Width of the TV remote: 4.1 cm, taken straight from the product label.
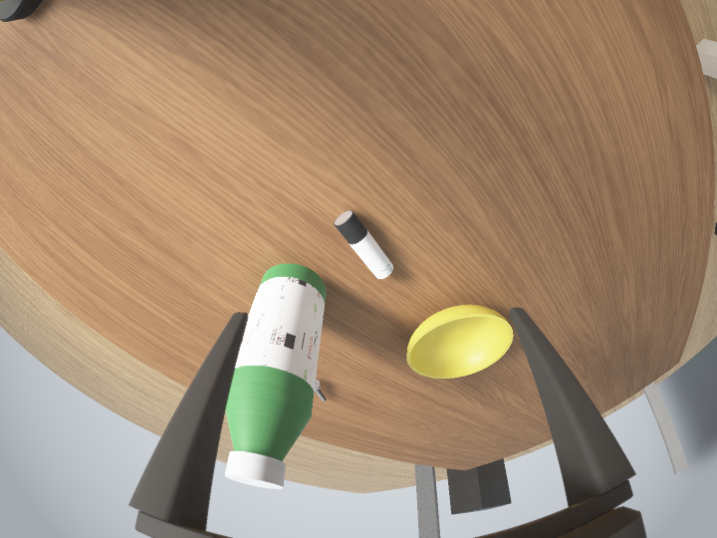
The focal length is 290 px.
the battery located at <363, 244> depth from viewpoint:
18.1 cm.
